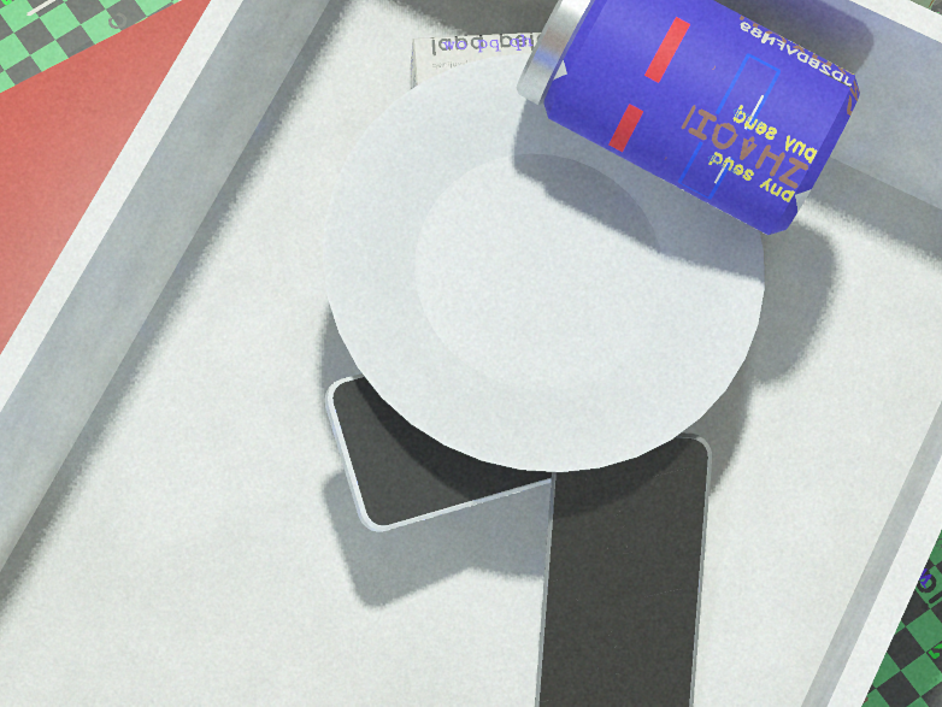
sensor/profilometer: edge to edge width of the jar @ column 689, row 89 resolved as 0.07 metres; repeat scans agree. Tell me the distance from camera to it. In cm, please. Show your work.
Real size: about 7.0 cm (from the question)
Edge pixels: (645, 169), (730, 9)
Size in pixels = sqrt((730 - 645)^2 + (169 - 9)^2) = 181 px
Focal length: about 2900 px
Depth = focal length * real size / size in pixels = 2900 * 7.0 / 181 = 112.2 cm
